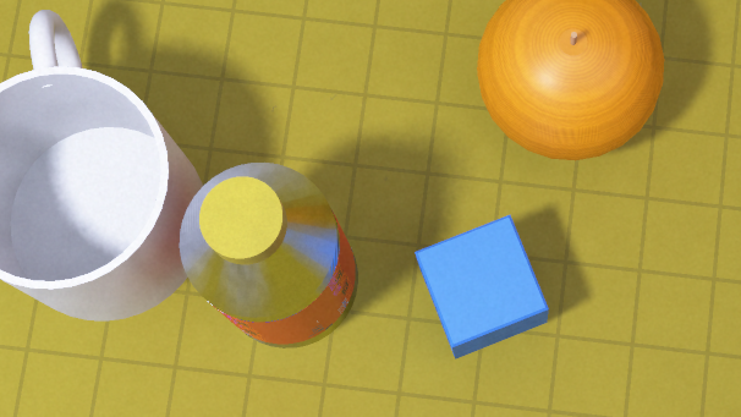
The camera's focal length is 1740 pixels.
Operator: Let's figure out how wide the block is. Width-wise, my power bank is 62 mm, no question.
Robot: 43 mm
